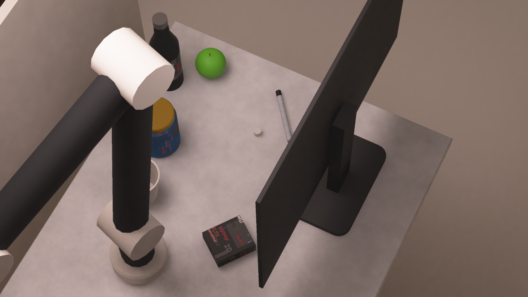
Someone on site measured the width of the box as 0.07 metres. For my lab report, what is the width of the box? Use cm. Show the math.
Real span = 7.0 cm (your figure)
No estimate is needed, so the answer is 7.0 cm.
